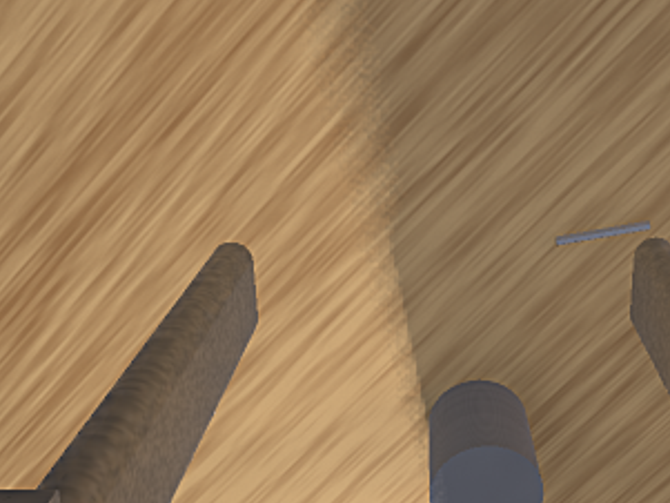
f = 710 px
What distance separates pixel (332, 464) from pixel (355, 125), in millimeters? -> 123 millimetres.
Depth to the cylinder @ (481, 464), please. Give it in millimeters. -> 218 millimetres.
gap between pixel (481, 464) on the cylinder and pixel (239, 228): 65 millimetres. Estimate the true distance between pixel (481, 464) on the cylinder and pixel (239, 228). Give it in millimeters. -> 65 millimetres.
